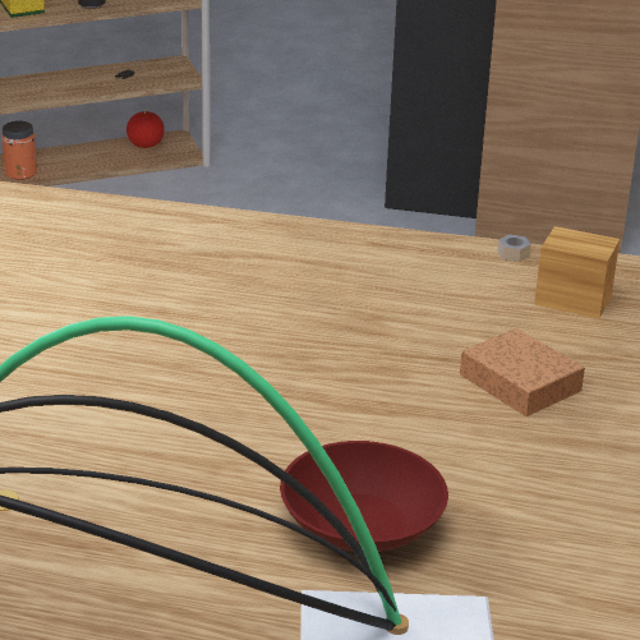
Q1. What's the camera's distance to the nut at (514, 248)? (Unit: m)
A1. 1.5

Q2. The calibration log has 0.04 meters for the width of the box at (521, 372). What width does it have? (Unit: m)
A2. 0.04

